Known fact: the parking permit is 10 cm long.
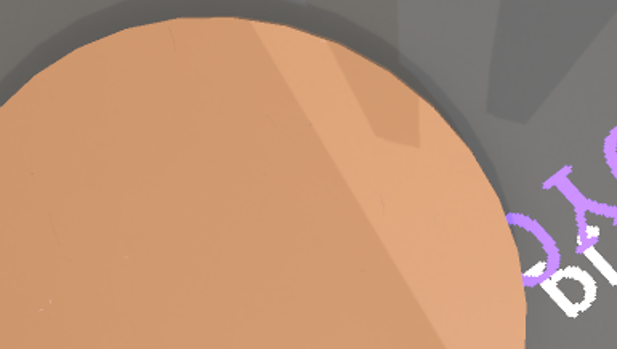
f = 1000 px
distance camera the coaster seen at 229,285 about 15.9 cm
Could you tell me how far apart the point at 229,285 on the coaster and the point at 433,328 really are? about 3.2 cm
